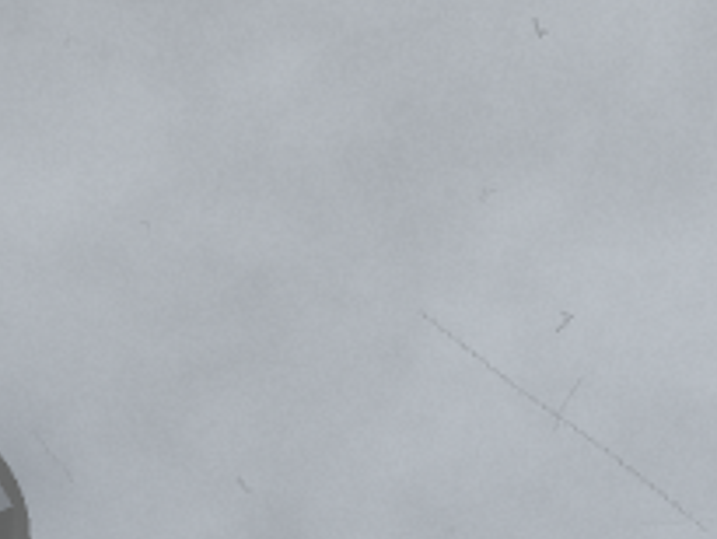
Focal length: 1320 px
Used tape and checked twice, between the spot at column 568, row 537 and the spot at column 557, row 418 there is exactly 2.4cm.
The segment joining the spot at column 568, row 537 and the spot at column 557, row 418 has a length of 2.4cm.
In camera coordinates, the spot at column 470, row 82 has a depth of 21.2cm.
